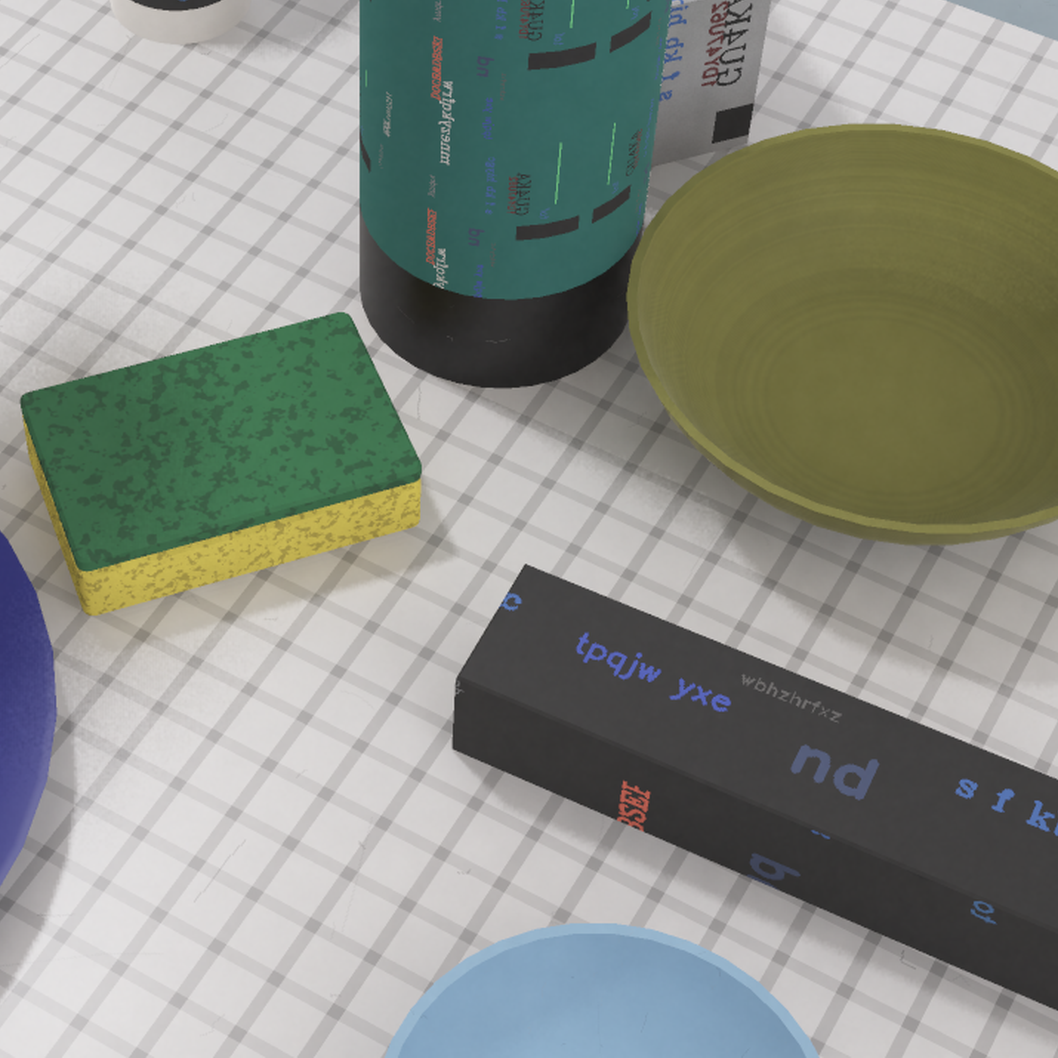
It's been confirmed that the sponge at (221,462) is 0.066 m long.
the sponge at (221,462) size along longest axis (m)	0.066
